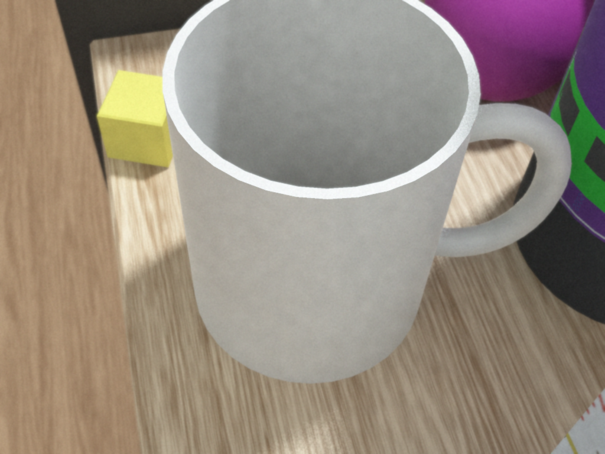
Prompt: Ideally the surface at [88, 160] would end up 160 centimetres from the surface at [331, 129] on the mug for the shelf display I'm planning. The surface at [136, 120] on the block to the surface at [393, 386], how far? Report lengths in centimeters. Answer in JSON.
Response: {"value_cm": 14}

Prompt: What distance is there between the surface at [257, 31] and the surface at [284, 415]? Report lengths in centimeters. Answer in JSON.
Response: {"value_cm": 12}

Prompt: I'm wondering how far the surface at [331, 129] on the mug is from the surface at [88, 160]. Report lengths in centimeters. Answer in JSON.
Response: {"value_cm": 102}

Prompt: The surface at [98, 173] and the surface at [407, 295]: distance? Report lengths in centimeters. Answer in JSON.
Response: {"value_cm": 104}

